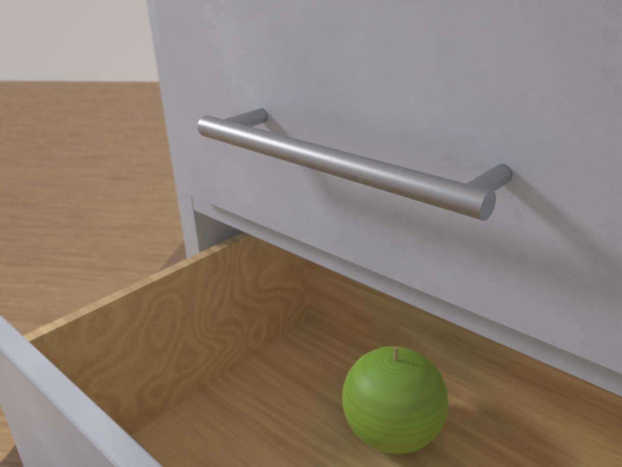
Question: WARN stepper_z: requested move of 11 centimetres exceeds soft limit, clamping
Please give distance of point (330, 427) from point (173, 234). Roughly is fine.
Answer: 227 centimetres.

